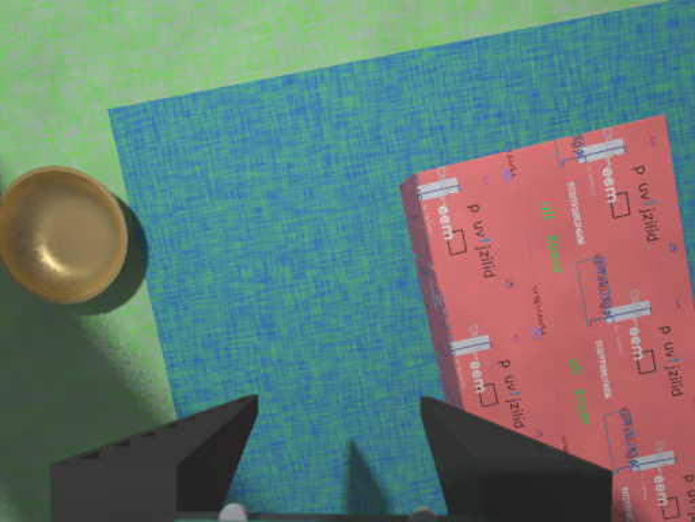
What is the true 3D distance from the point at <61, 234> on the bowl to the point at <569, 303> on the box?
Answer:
0.317 m
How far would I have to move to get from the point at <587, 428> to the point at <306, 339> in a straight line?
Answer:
0.172 m
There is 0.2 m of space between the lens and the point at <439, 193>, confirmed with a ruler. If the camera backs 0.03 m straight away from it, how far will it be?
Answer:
0.23 m
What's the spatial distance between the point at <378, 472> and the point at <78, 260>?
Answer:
0.263 m
